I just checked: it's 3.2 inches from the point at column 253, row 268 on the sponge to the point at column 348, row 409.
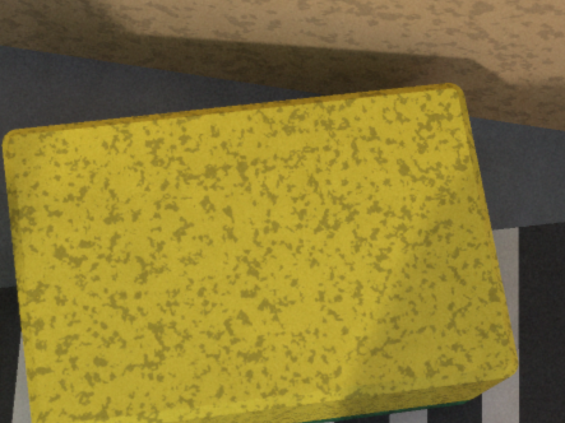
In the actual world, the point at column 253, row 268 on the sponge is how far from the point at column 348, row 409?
I get 3.2 inches.
